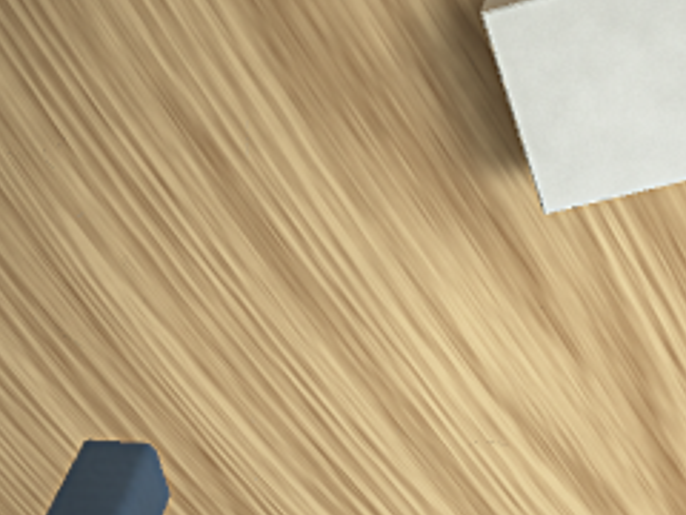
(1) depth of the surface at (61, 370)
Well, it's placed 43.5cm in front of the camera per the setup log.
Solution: 43.5cm
